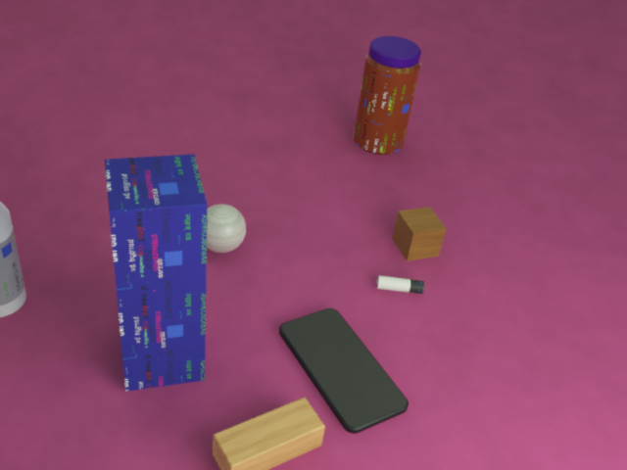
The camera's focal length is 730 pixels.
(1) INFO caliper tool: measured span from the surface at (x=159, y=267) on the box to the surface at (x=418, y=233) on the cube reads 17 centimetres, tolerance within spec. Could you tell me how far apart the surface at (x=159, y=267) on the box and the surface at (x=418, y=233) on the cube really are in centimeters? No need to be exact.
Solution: 17 centimetres
